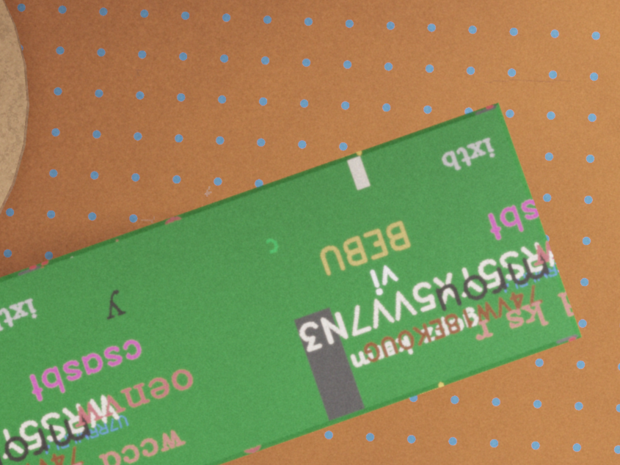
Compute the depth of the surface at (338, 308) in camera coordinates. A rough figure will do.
~39 cm
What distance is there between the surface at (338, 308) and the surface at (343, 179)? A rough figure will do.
~2 cm
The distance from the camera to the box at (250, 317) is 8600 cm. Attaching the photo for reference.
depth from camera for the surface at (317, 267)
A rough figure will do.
~39 cm
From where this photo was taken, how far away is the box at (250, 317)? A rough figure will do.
About 39 cm, going by the photo. Is 8600 cm a typo?
